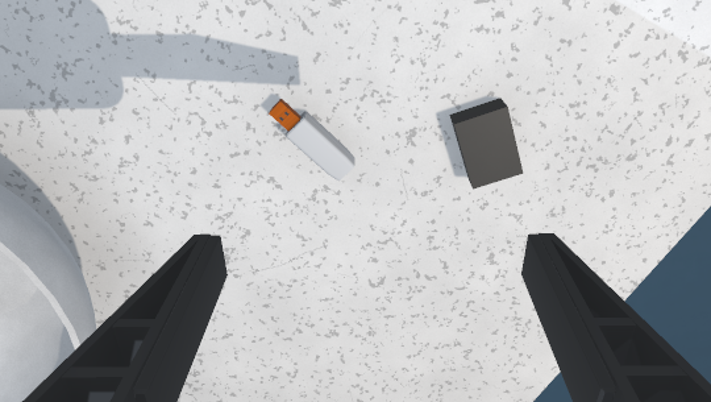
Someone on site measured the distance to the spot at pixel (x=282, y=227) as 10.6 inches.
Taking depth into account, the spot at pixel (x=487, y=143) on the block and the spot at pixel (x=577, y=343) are 6.1 inches apart.
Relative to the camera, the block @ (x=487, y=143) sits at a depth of 9.1 inches.
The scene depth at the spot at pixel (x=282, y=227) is 10.6 inches.
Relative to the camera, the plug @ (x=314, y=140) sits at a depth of 9.1 inches.
